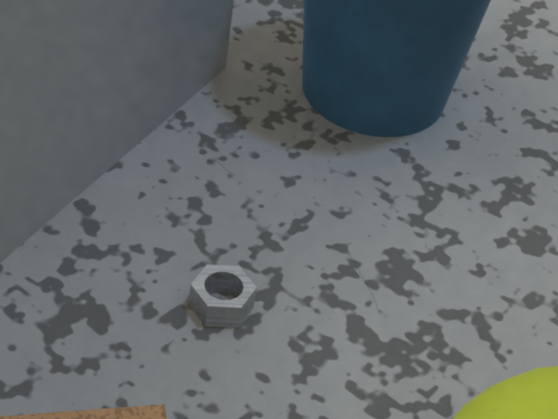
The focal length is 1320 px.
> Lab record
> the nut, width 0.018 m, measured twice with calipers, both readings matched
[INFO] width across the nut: 0.018 m
